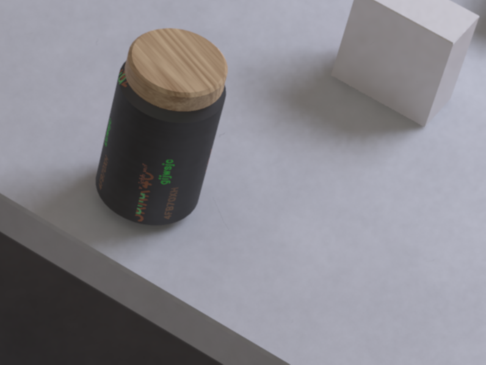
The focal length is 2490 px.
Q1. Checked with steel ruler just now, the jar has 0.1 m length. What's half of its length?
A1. 0.05 m.

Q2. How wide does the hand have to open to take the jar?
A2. 0.05 m.

